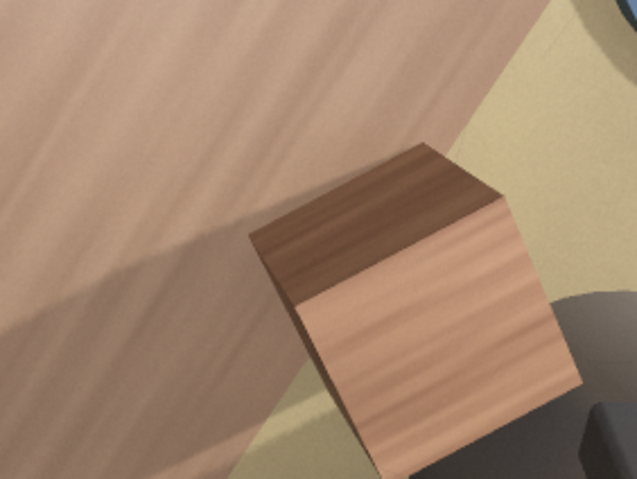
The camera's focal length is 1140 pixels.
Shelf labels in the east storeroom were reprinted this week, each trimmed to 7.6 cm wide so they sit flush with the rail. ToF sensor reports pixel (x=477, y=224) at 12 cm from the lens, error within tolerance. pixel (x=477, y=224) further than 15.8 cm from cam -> No.
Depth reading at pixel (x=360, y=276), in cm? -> ~11.8 cm.
